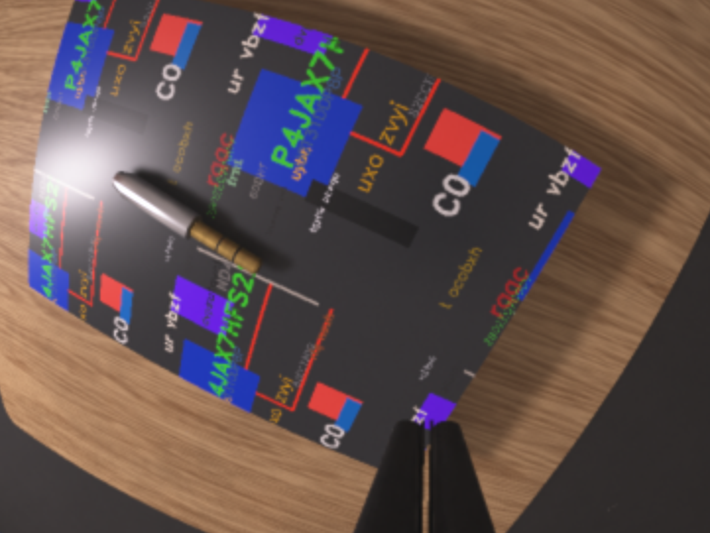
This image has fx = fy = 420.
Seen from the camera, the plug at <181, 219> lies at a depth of 14.4cm.
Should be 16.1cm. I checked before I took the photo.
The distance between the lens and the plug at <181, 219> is 16.1cm.
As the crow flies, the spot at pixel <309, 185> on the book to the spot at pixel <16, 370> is 33.8cm.
